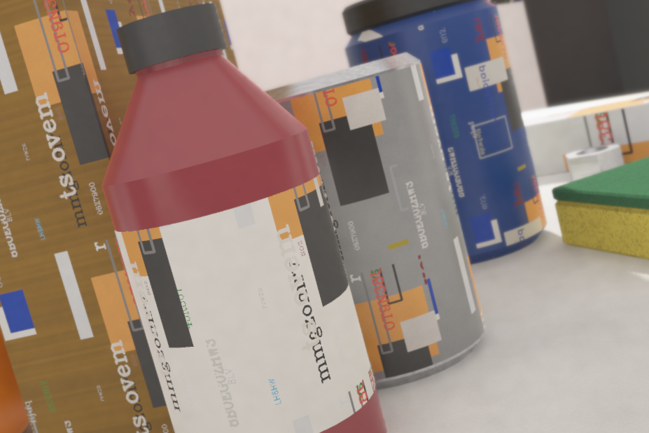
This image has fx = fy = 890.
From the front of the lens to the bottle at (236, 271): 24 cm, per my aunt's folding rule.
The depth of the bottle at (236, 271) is 24 cm.
